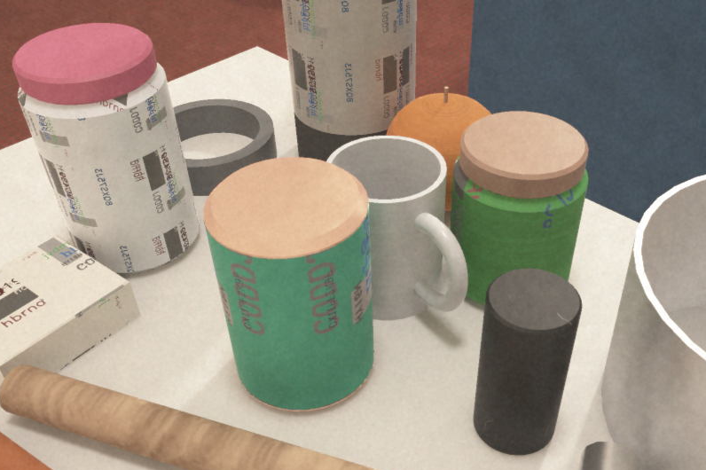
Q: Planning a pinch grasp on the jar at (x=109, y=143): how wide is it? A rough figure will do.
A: 3 inches
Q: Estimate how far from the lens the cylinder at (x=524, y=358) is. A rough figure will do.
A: 12 inches
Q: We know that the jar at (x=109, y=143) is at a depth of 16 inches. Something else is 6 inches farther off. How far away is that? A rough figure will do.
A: 22 inches
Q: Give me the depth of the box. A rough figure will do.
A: 16 inches
